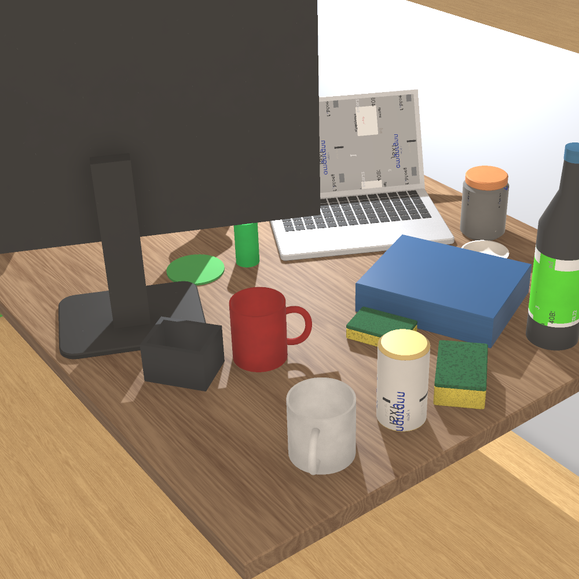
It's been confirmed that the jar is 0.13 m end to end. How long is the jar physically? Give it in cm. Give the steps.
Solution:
True size = 13.0 cm (given)
There's nothing to calculate: the length is 13.0 cm.
